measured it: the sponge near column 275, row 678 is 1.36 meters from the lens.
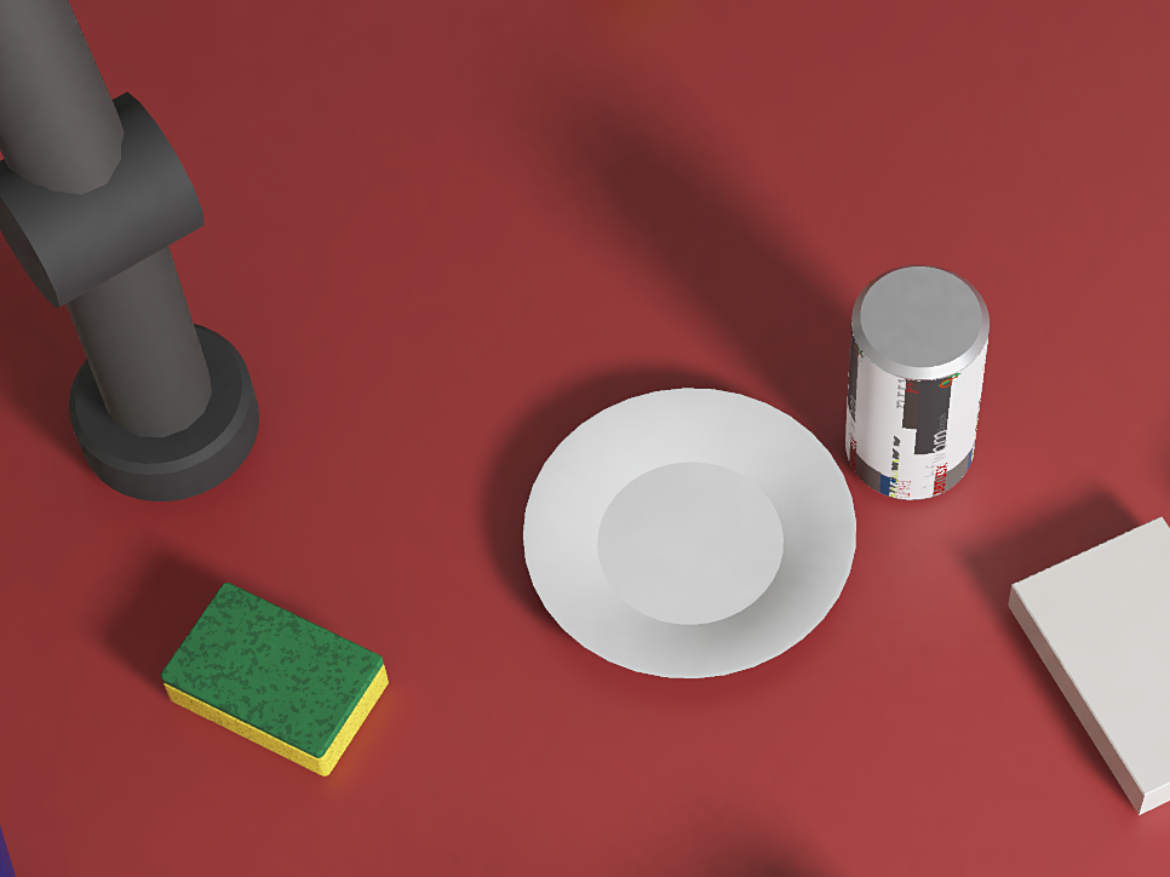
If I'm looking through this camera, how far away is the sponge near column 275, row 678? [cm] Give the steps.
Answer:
Depth = 136.0 cm (given)
So the depth is 136.0 cm.
